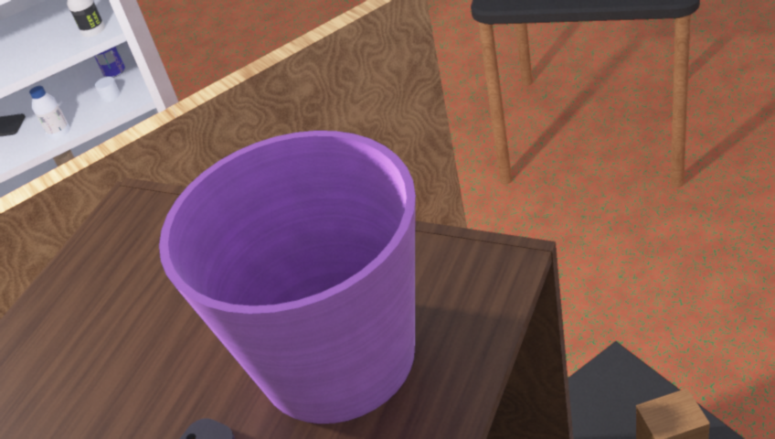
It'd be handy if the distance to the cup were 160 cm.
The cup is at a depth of 36.7 cm.
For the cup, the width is 8.1 cm.
